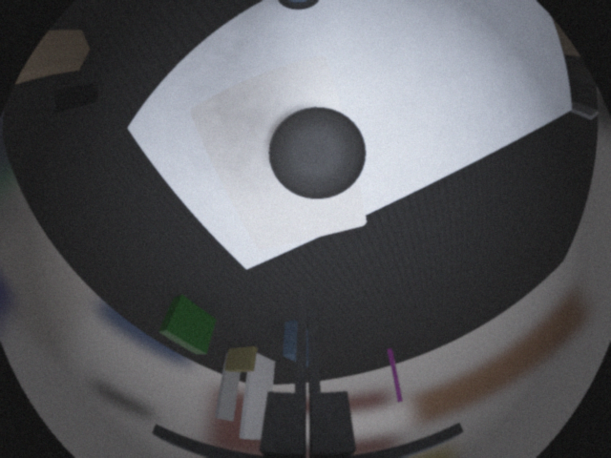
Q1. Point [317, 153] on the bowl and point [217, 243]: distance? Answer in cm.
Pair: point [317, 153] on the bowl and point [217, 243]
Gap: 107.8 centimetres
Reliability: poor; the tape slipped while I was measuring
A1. Estimated: 120.8 centimetres.

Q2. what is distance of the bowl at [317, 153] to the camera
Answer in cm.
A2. About 41.2 centimetres.

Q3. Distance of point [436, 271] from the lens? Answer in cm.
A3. Looks like 157.3 centimetres.

